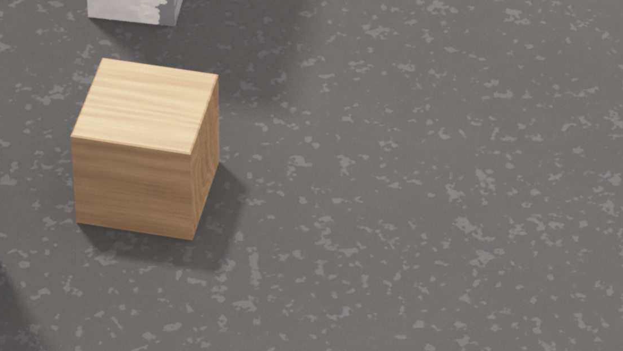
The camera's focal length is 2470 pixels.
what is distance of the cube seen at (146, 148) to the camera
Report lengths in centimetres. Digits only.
90.5
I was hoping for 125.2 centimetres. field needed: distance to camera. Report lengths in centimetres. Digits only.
90.5
